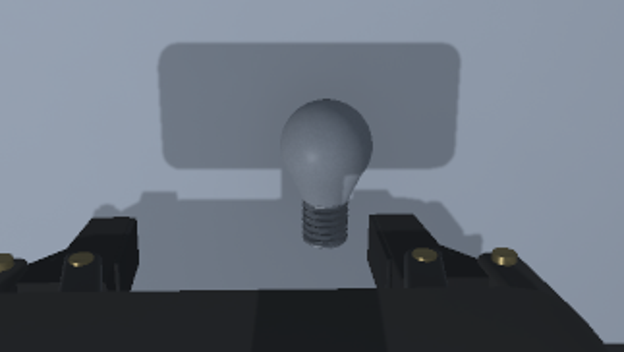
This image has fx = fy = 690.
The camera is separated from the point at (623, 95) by 21 centimeters.
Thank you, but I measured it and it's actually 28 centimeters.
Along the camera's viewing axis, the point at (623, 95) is 28 centimeters out.
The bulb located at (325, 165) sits 25 centimeters from the camera.
